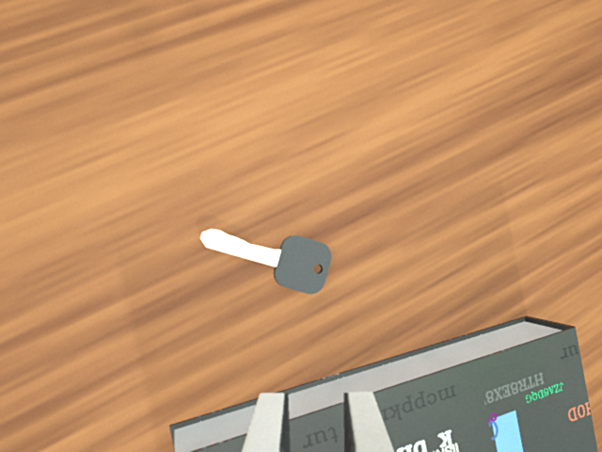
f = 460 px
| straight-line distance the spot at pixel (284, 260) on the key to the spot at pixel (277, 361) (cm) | 4.2 |
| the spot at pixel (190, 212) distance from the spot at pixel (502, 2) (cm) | 18.1 |
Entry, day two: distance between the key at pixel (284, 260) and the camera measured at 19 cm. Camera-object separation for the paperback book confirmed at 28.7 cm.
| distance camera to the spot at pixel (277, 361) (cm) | 19.1 |
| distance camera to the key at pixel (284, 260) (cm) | 19 |
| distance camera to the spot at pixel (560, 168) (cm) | 23.4 |
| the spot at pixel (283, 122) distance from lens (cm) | 19.5 |
